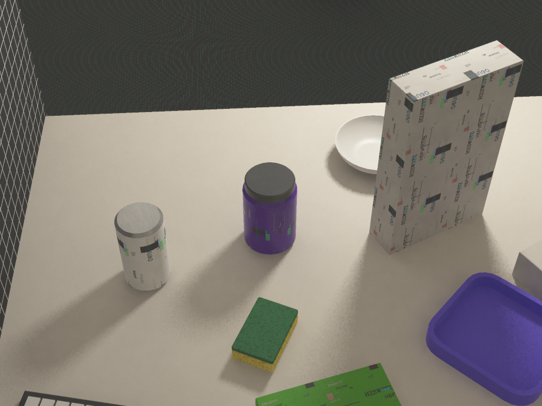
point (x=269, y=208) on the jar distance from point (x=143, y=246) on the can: 18.2 cm.
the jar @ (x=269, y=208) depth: 112.8 cm.
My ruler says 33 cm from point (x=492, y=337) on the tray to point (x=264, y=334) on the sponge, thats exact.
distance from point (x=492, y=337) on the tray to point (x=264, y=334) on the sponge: 33 cm.
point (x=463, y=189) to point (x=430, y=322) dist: 23.2 cm.
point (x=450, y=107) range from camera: 111.1 cm.
